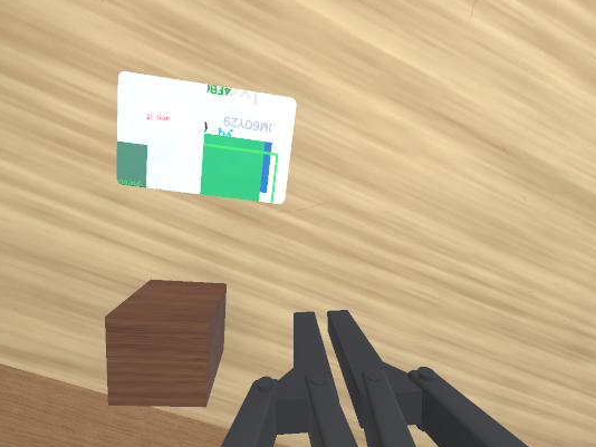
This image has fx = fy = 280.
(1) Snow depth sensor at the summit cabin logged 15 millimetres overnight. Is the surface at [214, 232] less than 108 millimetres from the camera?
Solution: No.
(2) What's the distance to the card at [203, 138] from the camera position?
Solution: Close to 139 millimetres.
